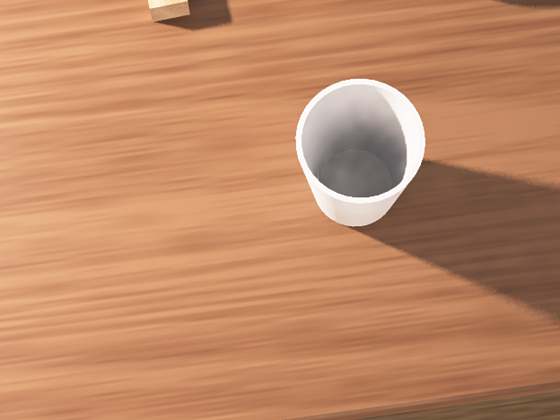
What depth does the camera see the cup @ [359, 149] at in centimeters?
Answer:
roughly 117.6 centimetres
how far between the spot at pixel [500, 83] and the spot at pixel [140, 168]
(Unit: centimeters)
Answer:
roughly 22.7 centimetres
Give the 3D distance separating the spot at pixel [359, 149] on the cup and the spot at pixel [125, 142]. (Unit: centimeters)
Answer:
roughly 14.3 centimetres
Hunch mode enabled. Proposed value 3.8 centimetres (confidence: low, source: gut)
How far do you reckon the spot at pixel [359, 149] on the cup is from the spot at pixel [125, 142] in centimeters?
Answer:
roughly 14.3 centimetres
